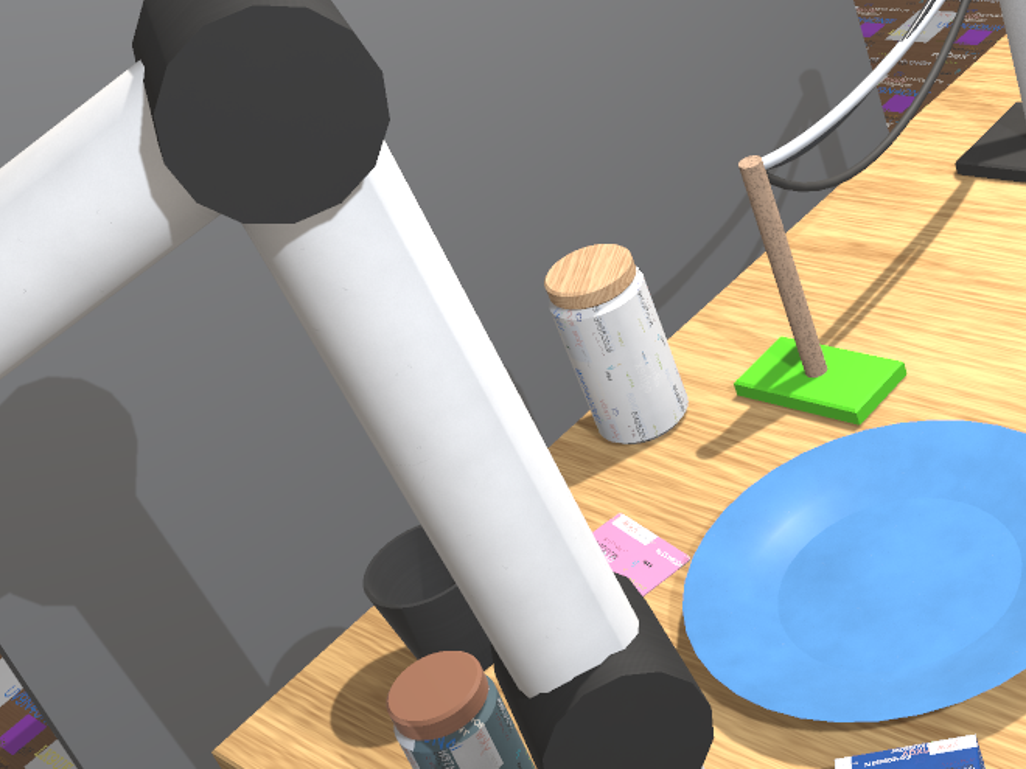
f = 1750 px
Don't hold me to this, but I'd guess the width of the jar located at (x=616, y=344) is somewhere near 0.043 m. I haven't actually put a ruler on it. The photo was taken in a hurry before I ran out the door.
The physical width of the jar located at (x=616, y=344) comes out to 0.071 m.
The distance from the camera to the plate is 1.097 m.
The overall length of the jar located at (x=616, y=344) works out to 0.148 m.
